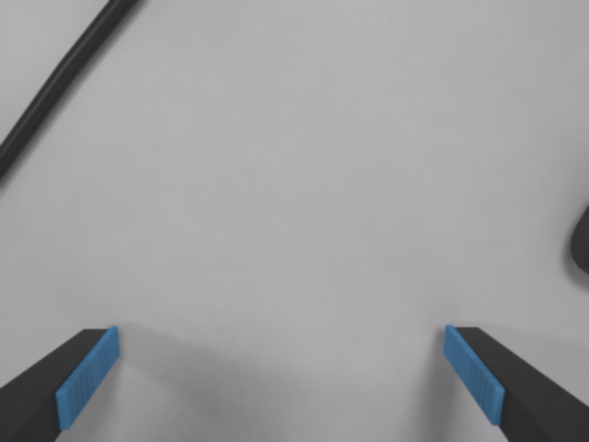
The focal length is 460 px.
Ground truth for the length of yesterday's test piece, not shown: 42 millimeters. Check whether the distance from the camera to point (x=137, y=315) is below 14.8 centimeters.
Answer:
Yes
